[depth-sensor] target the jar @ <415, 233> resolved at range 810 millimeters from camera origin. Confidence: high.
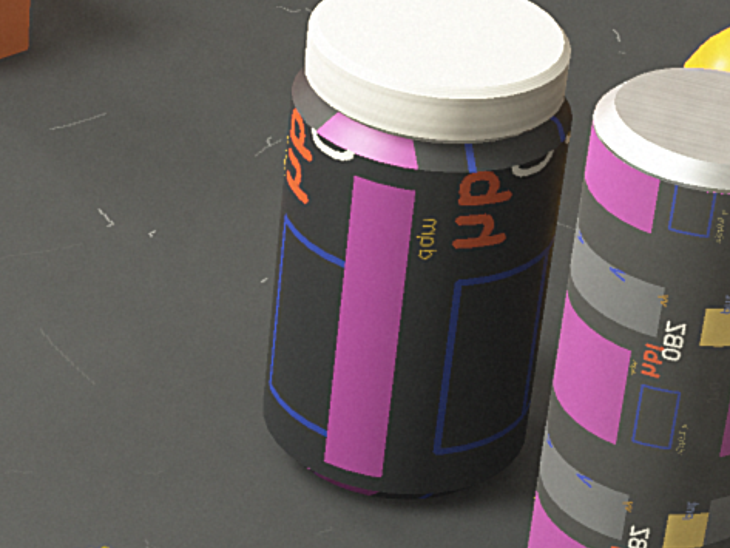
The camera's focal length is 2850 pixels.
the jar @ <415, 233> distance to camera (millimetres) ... 810
